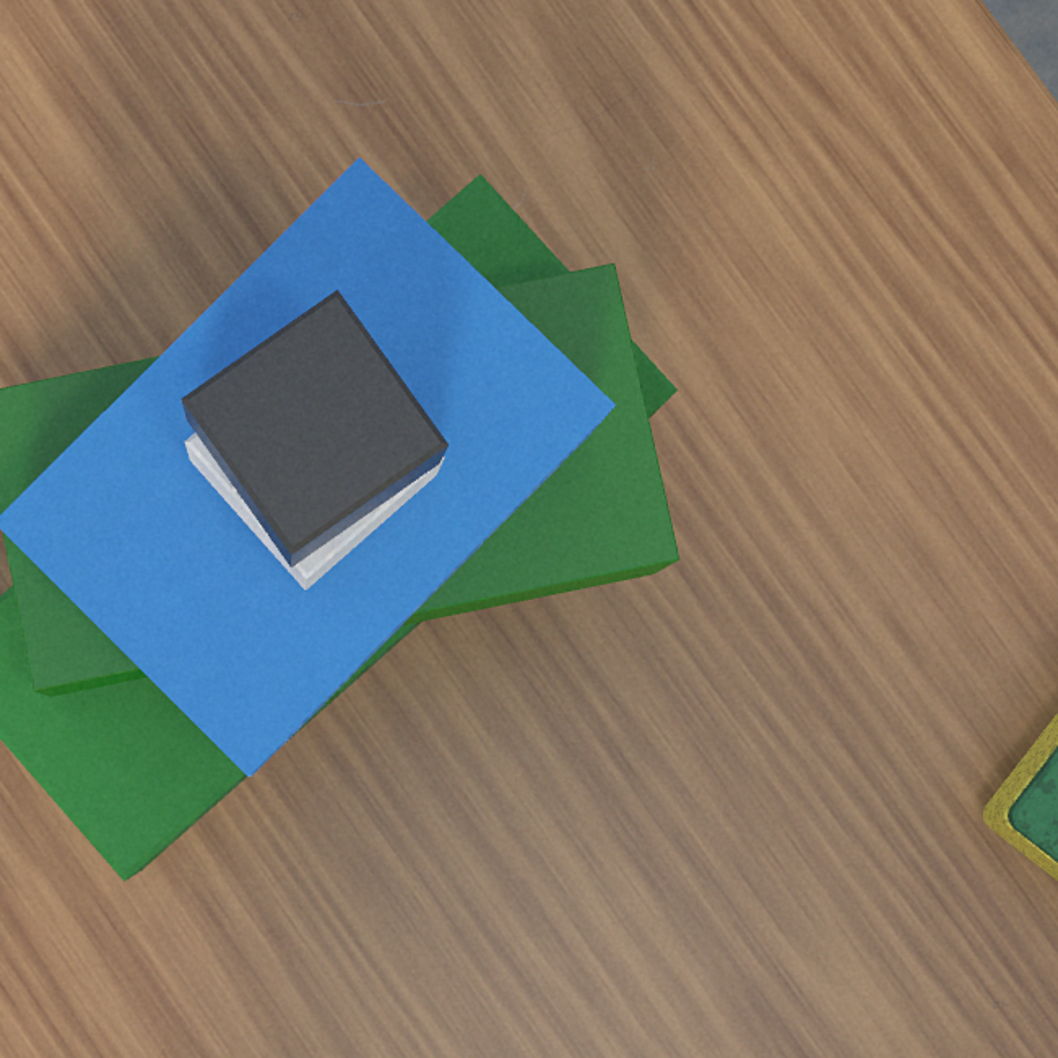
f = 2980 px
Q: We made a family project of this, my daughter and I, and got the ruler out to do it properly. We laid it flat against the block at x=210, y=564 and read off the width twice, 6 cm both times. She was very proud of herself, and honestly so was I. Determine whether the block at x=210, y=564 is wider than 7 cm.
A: No.
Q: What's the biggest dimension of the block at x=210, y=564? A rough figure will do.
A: It's 9 cm long.
